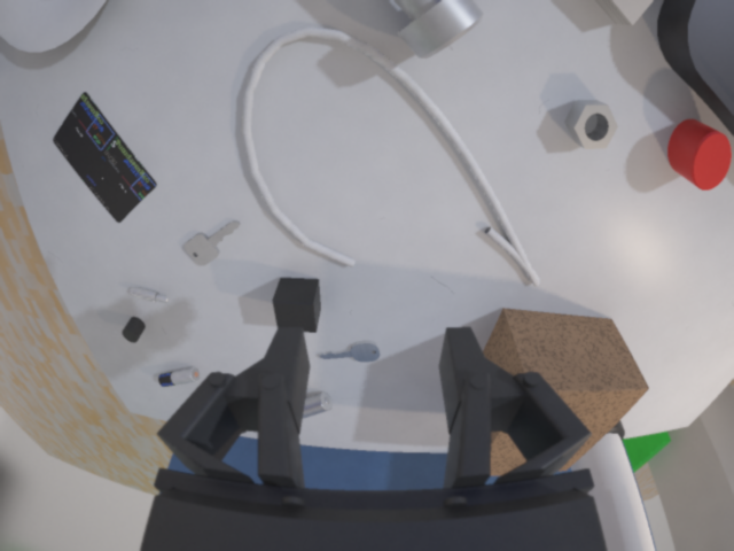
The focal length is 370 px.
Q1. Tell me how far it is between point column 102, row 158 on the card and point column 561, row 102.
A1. approx. 29 cm

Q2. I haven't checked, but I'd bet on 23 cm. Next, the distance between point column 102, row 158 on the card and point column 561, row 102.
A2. approx. 29 cm

